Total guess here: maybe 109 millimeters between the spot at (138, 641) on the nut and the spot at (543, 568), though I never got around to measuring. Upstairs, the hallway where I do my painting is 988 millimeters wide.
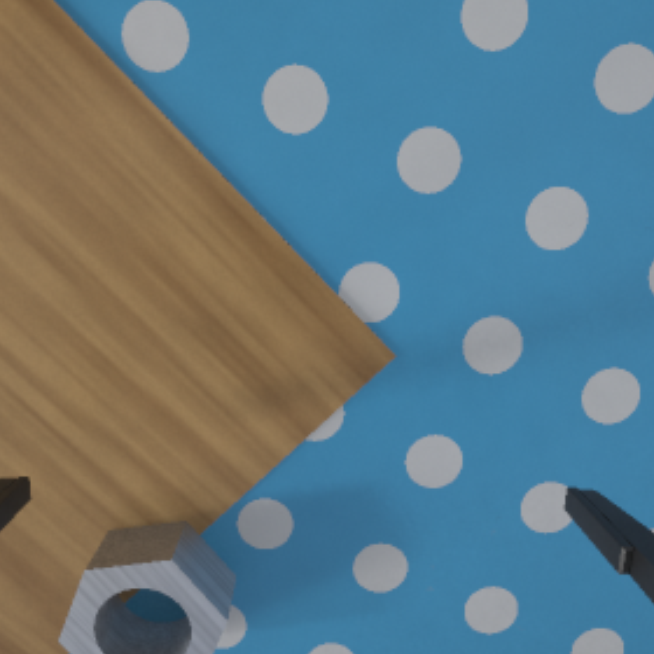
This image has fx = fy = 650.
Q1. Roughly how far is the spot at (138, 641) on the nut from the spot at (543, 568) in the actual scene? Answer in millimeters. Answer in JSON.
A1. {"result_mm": 97}

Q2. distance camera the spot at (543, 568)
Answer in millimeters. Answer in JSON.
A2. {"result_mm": 155}

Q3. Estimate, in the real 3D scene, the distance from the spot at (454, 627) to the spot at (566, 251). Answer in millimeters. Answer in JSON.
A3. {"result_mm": 94}

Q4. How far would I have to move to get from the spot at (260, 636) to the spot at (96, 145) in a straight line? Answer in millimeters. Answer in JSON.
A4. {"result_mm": 120}

